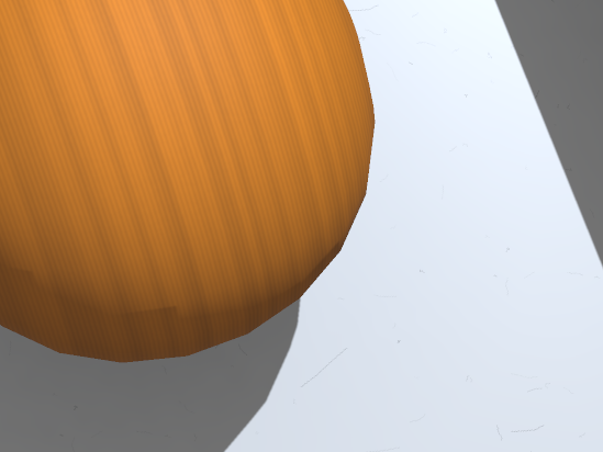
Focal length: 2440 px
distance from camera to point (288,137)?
12.9 inches
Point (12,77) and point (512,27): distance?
4.3 inches
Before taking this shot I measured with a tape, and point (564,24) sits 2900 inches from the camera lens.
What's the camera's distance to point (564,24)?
I think there's been a mix-up: it looks like 15.8 inches, not 2900 inches.
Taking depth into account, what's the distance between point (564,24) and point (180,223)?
4 inches
